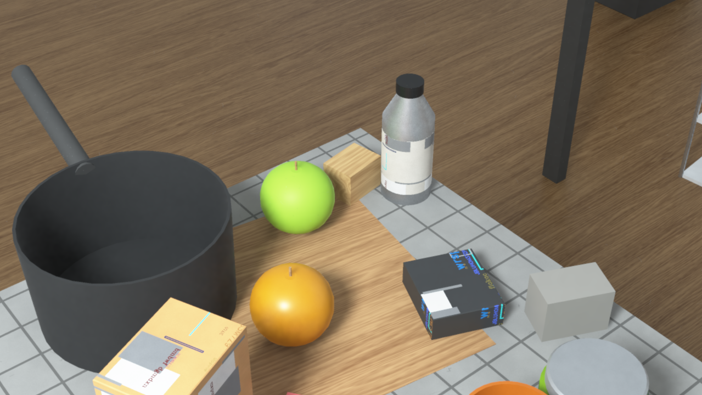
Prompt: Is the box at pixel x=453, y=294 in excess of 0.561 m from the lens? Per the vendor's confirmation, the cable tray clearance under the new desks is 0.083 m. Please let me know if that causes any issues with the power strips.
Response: Yes.

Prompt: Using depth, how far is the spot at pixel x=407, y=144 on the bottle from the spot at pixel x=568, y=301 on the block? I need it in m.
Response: Roughly 0.252 m.

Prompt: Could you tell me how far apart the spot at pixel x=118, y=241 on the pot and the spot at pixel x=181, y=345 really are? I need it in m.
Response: Roughly 0.349 m.

